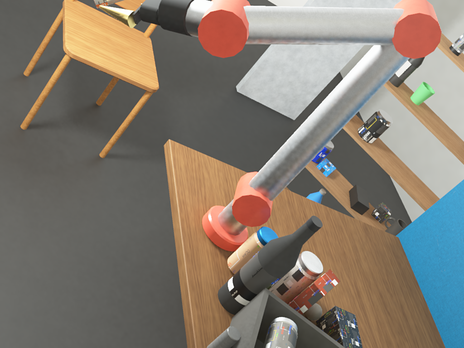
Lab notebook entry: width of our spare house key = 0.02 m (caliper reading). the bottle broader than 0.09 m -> No
